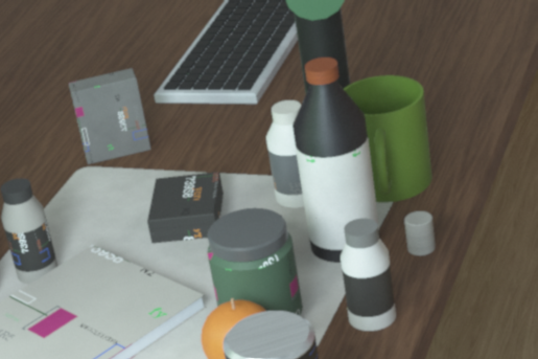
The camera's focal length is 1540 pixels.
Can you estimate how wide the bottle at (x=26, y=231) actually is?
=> 0.04 m
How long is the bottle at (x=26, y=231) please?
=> 0.1 m
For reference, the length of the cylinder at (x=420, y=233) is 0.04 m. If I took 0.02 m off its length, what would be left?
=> 0.02 m
